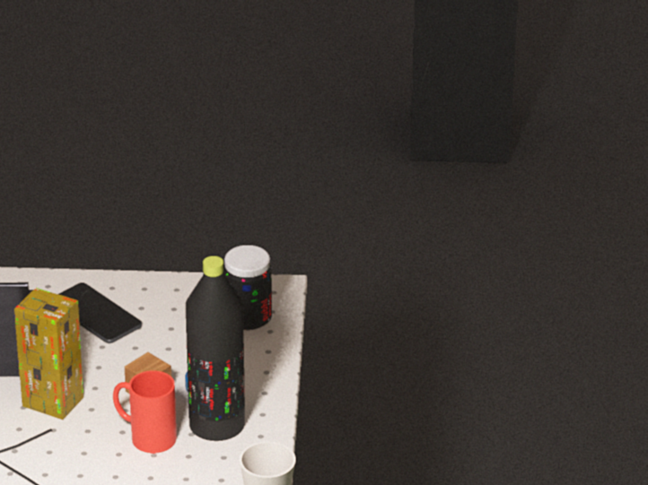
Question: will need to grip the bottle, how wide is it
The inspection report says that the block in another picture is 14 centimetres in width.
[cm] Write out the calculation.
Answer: Depth ≈ 414.8 cm
Endpoints: (187, 349), (243, 347)
Size in the image = √((243 - 187)² + (349 - 347)²) = 56 px
Focal length ≈ 2730 px
Physical size = depth × size in the image / focal length = 414.8 × 56 / 2730 = 8.5 cm
